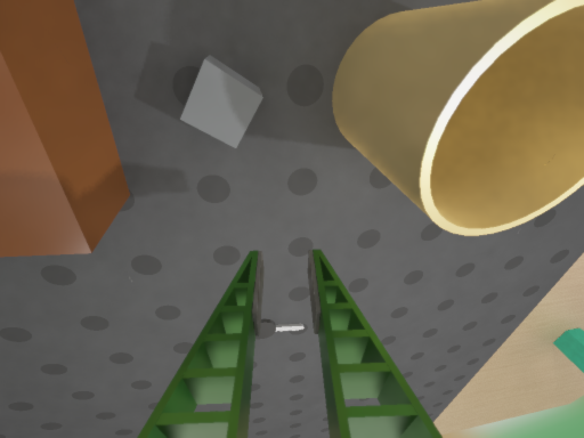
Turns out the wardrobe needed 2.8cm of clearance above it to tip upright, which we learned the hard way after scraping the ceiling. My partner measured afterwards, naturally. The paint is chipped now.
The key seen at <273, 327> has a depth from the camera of 25cm.
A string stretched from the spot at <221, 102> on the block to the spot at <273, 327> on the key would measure 21cm.
